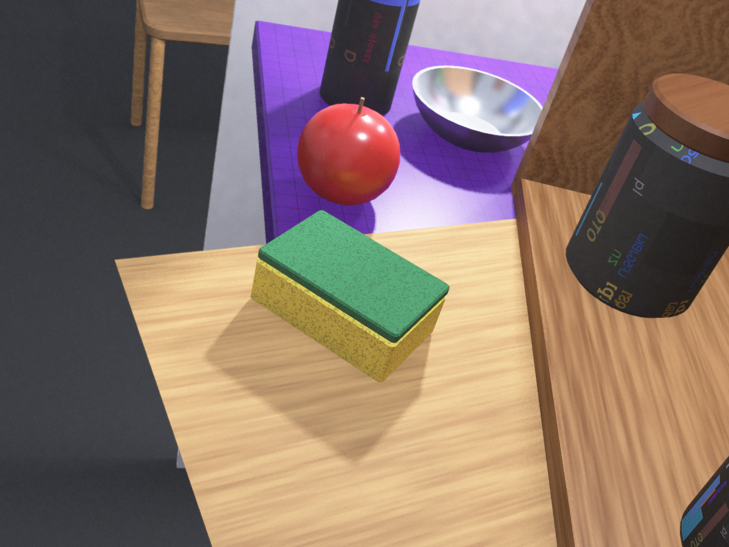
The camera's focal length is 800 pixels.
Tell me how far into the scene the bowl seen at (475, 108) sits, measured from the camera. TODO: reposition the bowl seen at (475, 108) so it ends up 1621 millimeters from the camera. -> 669 millimeters.
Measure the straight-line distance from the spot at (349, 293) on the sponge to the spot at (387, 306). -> 21 millimeters.
